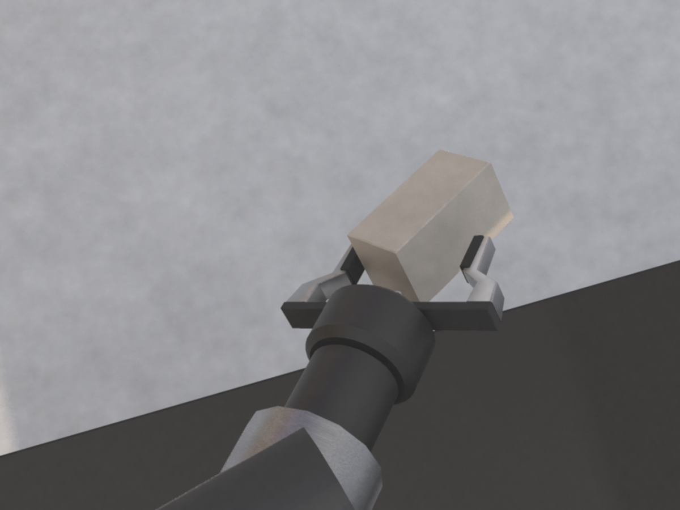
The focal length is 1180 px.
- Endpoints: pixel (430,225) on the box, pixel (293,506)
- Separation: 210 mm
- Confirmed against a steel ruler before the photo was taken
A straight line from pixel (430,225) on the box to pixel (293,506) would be 210 mm long.
